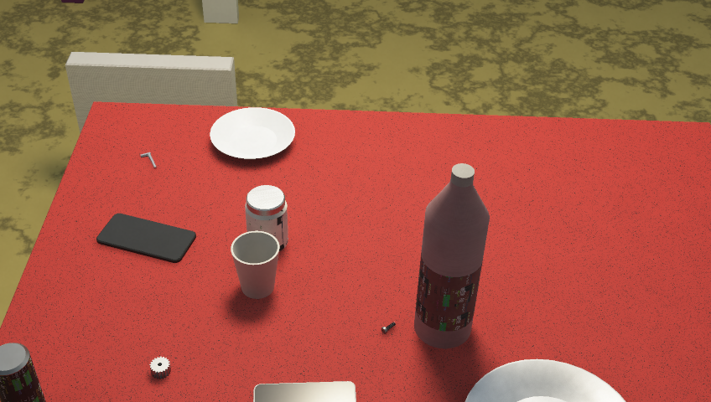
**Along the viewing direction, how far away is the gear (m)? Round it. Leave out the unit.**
1.3

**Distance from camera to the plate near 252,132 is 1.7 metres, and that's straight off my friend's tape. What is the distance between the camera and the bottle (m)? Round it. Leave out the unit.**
1.2

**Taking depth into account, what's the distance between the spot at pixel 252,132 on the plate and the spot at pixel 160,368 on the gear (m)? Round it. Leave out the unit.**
0.6

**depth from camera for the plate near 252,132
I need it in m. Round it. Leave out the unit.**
1.7

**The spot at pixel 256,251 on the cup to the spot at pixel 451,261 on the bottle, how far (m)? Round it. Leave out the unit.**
0.3

